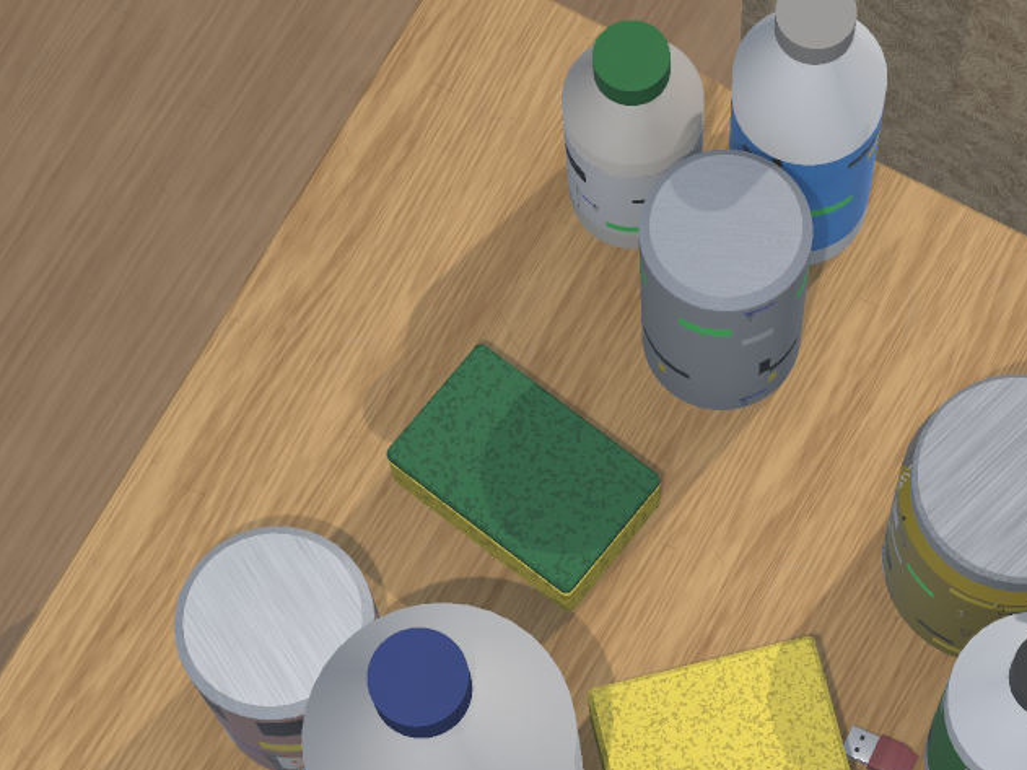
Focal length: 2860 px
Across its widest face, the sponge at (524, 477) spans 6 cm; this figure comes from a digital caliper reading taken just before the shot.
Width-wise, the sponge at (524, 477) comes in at 6 cm.
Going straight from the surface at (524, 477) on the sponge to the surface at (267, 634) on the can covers 13 cm.
